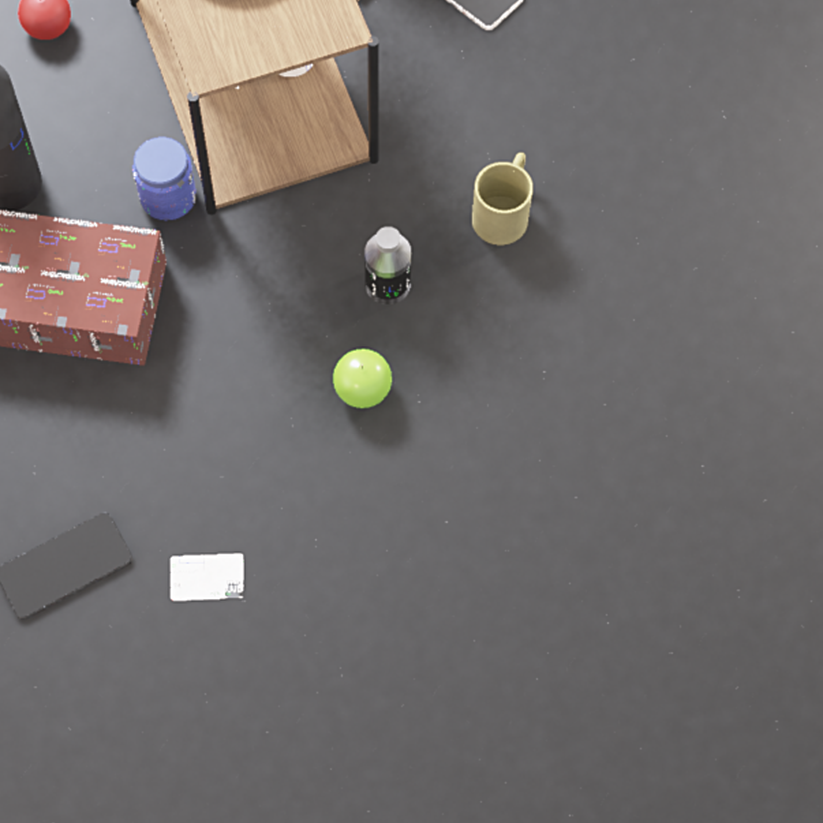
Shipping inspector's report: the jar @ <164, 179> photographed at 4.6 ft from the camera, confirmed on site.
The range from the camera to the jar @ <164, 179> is 4.6 ft.
